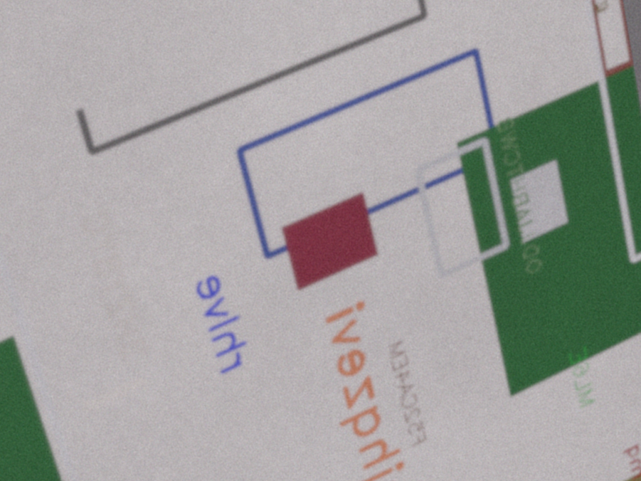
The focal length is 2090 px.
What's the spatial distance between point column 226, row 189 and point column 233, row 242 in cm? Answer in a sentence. From point column 226, row 189 to point column 233, row 242 it is 0.6 cm.
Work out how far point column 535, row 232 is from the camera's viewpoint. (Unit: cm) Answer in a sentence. The camera sees point column 535, row 232 at a depth of 22.5 cm.
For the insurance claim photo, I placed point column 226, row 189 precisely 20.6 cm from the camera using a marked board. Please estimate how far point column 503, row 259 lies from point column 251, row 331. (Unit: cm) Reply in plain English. Straight-line distance, point column 503, row 259 to point column 251, row 331: 3 cm.
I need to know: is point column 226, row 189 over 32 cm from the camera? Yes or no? No
